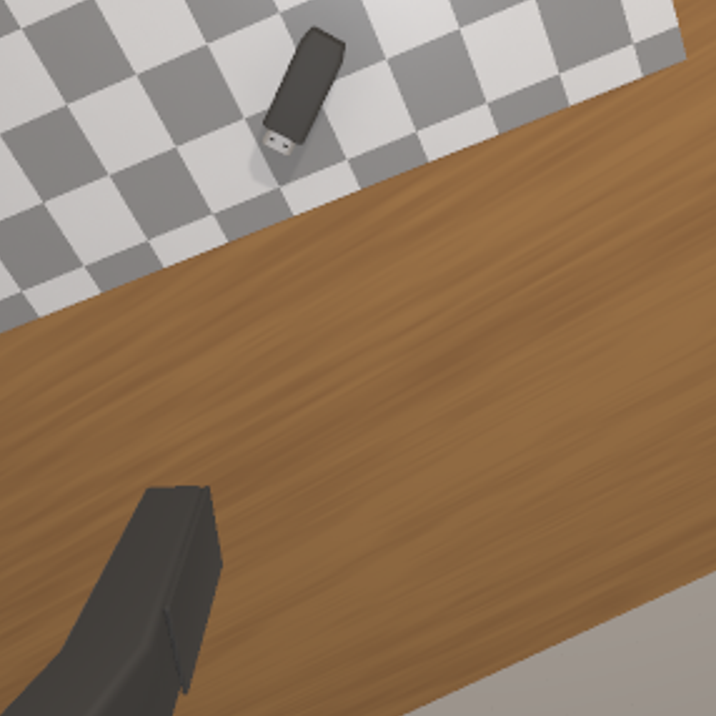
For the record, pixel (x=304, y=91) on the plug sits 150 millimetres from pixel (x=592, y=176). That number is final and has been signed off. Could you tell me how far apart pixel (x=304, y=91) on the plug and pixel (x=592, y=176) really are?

Straight line: 150 millimetres.

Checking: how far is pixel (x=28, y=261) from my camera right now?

That's 478 millimetres.

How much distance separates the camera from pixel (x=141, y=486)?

547 millimetres.

